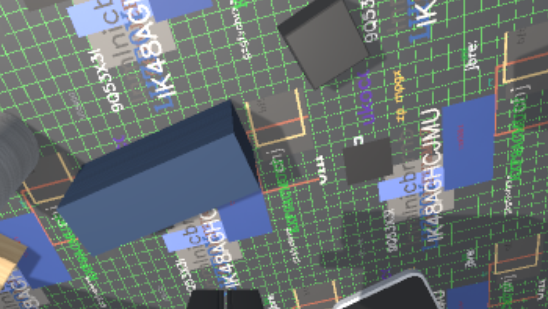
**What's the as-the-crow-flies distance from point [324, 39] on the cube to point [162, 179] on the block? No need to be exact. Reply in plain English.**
Just about 11 centimeters.

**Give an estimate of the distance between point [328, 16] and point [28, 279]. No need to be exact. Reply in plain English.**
I'd say 28 centimeters.

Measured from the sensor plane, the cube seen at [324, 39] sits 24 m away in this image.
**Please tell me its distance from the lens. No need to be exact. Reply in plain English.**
24 m can't be right. It looks like about 24 centimeters.

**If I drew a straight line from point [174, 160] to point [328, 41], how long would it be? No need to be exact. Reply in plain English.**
Estimated: 10 centimeters.

